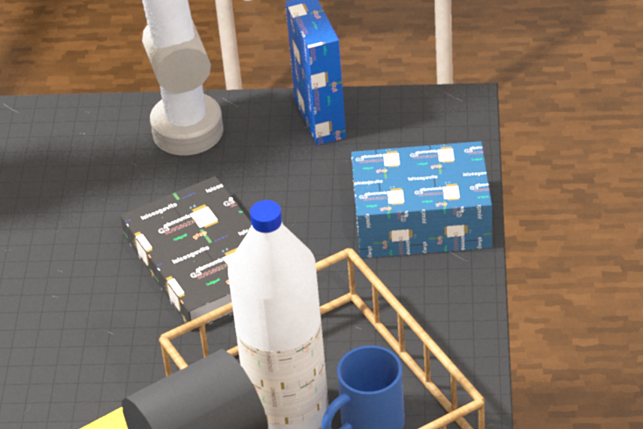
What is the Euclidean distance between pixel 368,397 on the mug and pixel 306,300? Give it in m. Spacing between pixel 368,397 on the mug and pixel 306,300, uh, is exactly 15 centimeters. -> It's 0.15 m.
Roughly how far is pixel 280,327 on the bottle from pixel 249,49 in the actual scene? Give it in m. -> Straight line: 1.96 m.
